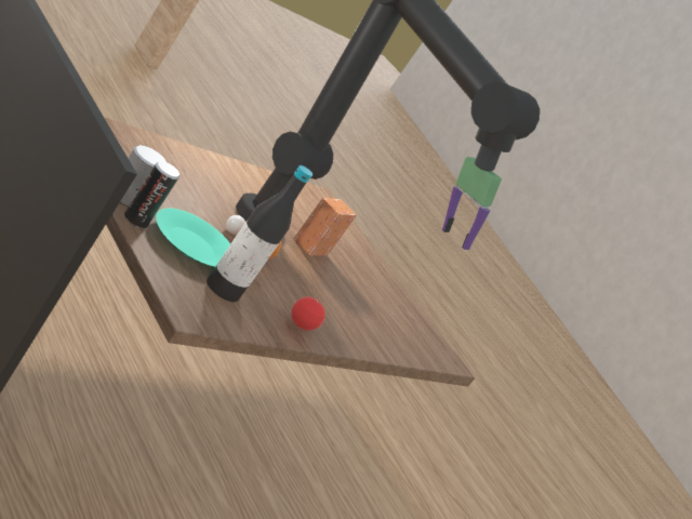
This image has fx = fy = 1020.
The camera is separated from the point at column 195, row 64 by 17.2ft.
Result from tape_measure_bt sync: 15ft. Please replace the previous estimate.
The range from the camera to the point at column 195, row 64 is 15ft.
